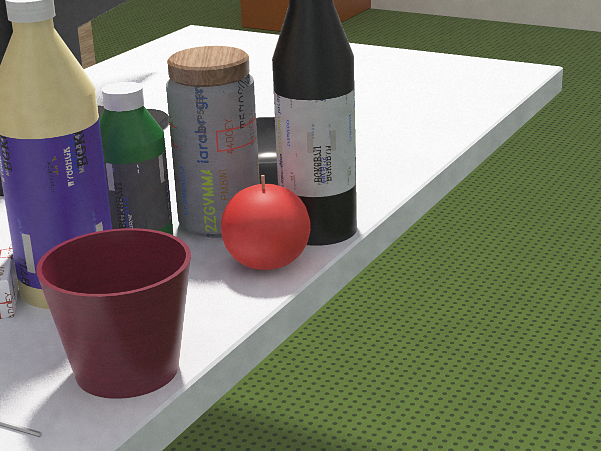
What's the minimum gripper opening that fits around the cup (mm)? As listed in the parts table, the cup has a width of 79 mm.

79 mm

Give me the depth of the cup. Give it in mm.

approximately 631 mm

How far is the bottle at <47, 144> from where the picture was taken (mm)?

approximately 718 mm

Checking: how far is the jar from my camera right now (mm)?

approximately 822 mm

